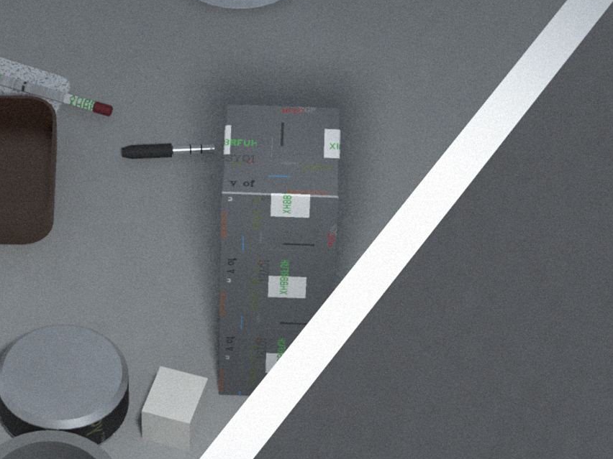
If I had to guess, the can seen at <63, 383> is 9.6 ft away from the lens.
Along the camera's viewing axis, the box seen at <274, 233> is 6.7 ft out.
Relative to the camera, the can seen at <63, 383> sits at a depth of 7 ft.
